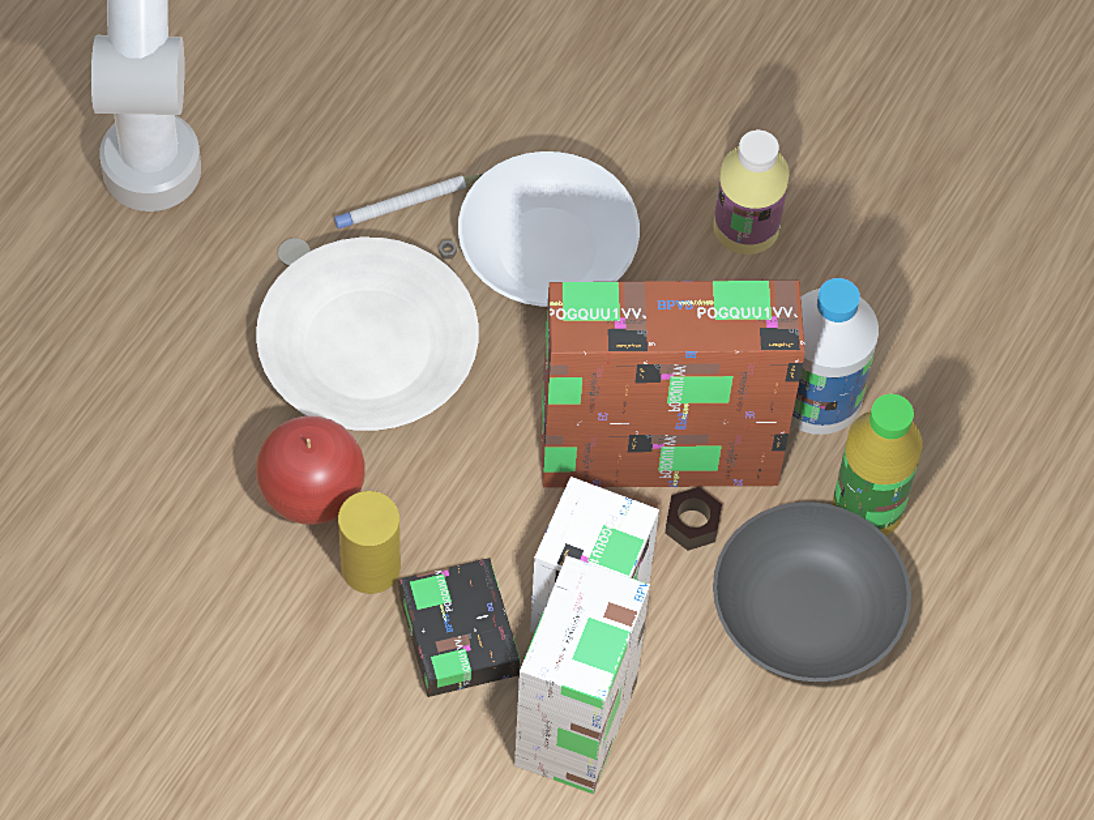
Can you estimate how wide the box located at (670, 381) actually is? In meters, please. About 0.18 metres.
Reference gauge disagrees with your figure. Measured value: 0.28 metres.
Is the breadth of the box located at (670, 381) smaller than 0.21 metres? Nope.
